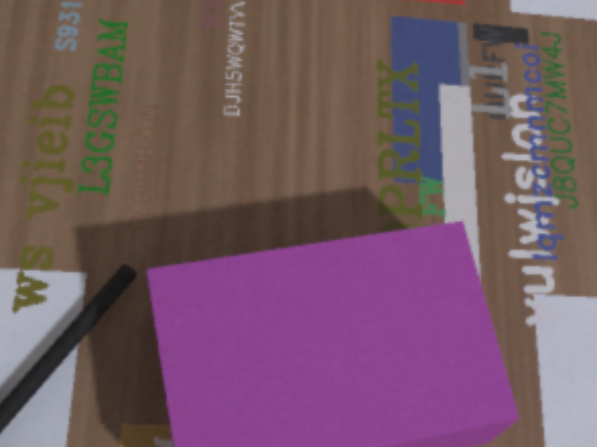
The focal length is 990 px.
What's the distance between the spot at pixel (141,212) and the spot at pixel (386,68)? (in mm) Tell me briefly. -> roughly 79 mm
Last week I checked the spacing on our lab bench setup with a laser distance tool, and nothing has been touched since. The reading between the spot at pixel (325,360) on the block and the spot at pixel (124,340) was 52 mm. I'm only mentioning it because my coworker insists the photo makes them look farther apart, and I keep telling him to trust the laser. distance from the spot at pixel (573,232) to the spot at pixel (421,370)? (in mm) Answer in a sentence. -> I get 71 mm.
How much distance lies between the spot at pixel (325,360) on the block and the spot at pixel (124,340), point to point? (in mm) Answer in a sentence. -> I get 52 mm.
